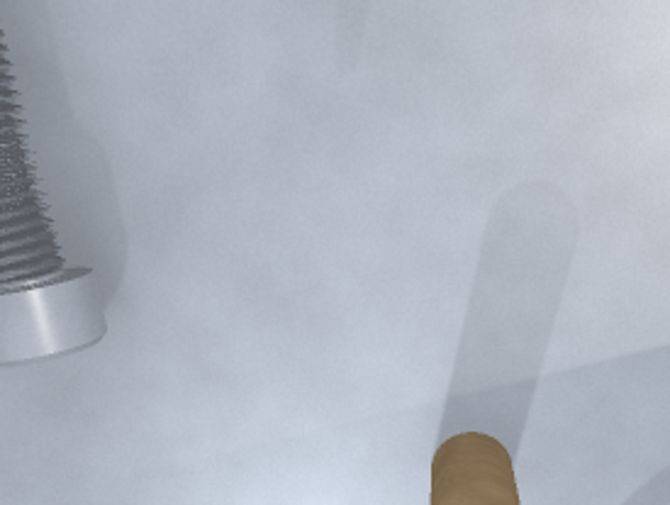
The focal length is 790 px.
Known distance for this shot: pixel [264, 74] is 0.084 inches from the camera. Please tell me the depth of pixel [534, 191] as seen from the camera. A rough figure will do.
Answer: 8 inches
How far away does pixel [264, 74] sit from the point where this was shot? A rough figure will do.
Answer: 0.084 inches can't be right. It looks like about 8 inches.
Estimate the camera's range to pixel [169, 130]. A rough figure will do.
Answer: 8 inches
